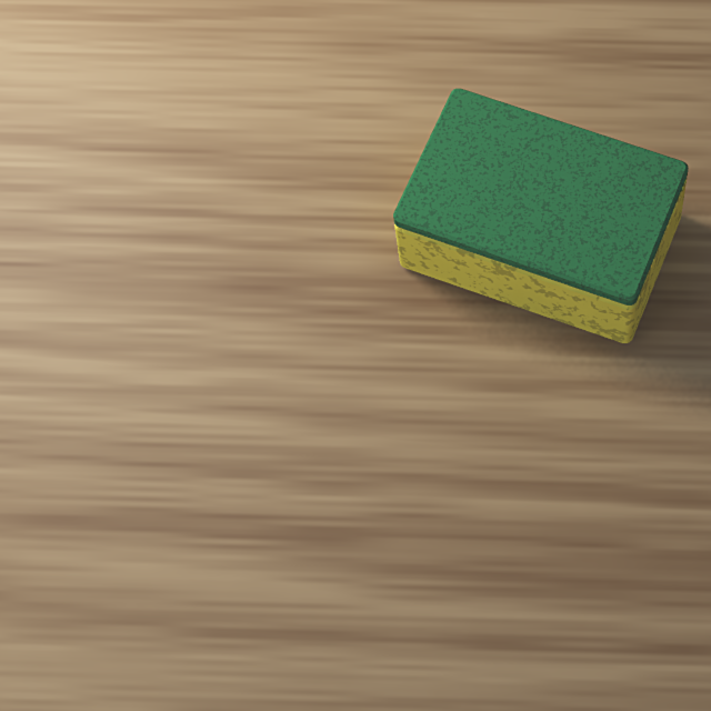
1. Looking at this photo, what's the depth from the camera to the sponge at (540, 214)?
24.2 inches
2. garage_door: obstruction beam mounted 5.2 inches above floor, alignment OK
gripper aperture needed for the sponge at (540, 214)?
3.6 inches
